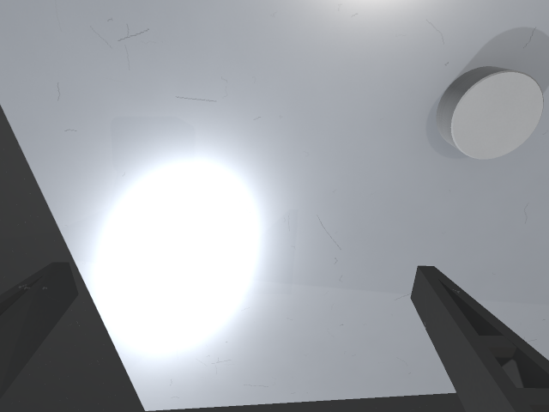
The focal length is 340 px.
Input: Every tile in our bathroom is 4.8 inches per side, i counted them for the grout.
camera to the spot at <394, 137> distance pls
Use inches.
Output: 8
